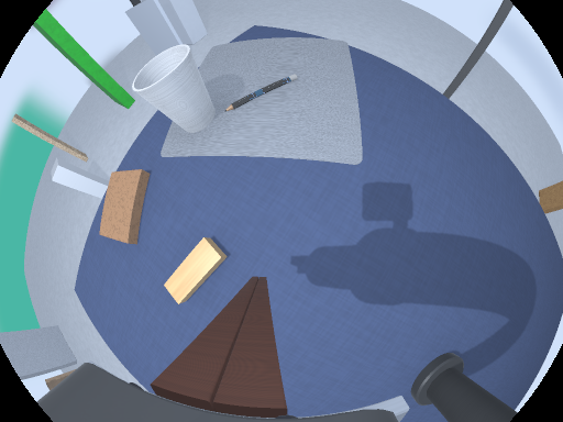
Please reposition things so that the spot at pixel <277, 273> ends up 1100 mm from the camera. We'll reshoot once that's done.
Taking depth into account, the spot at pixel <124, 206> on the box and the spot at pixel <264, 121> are 236 mm apart.
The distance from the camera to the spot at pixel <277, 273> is 201 mm.
